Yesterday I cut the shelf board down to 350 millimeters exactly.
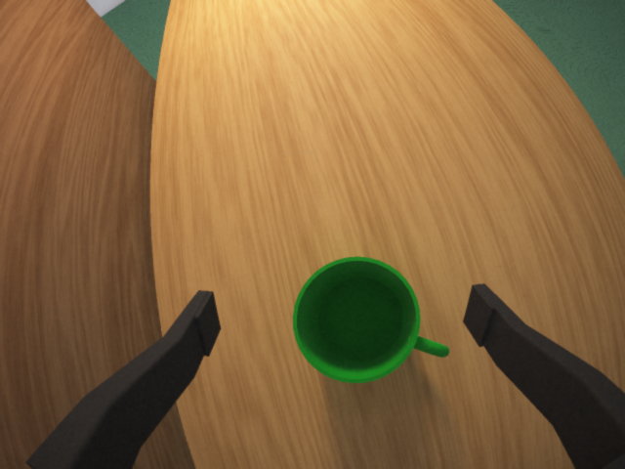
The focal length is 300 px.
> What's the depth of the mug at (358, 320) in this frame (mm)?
289
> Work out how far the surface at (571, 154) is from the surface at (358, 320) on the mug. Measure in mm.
355
